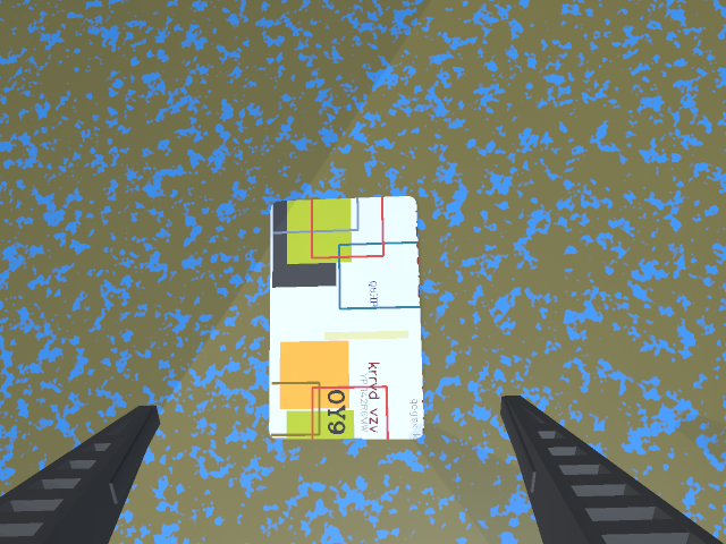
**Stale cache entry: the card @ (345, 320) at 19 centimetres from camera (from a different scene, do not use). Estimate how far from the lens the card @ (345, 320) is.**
About 18.9 centimetres from the camera.

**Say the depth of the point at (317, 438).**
Roughly 18.4 centimetres from the viewpoint.

